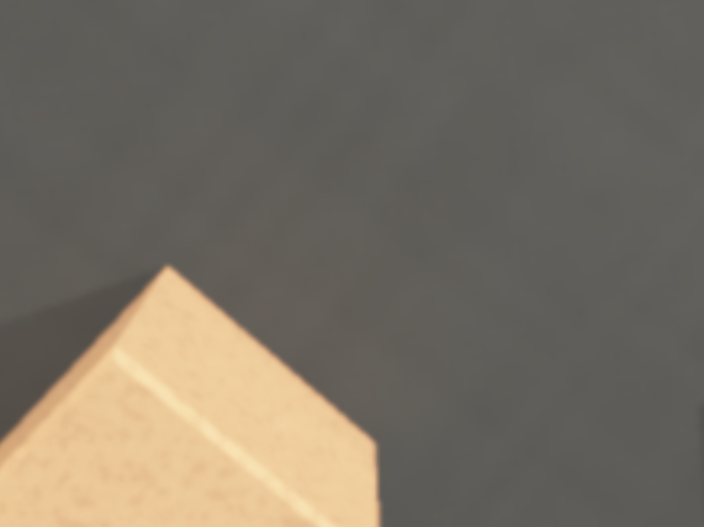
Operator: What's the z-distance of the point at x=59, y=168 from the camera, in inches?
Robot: Roughly 6.3 in from the viewpoint.
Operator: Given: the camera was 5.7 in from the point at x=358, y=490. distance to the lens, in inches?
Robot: That's given as 5.7 in.
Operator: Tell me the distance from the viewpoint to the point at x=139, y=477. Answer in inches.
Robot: That's 5 in.
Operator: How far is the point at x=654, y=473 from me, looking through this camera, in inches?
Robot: Depth: 6.6 in.
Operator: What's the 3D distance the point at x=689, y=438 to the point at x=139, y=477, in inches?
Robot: It comes to 2.7 in.
